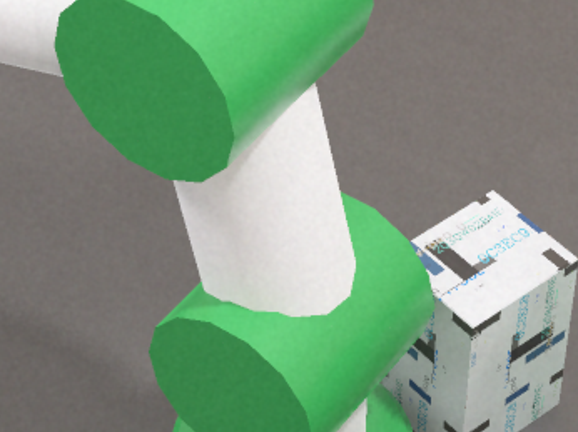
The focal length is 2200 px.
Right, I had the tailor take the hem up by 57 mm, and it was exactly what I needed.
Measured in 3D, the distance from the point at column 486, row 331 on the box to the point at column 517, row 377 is 67 mm.
